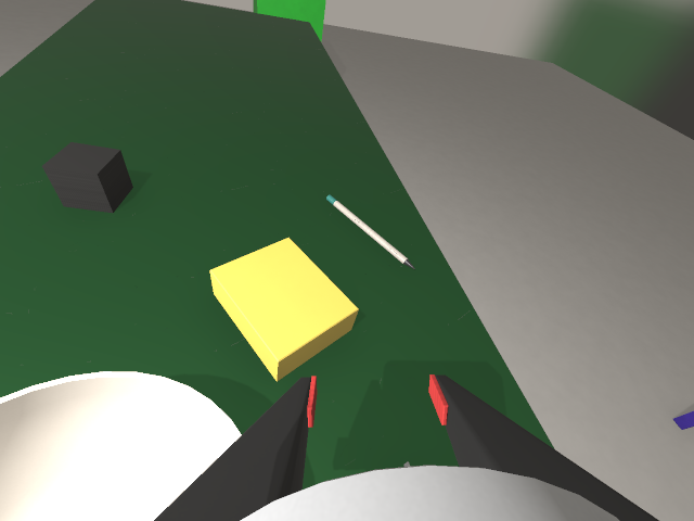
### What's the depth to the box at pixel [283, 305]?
Approximately 257 millimetres

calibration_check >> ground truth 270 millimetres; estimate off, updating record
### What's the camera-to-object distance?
270 millimetres

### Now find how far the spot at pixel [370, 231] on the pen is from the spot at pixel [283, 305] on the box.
Approximately 169 millimetres

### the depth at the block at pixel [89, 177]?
Approximately 321 millimetres

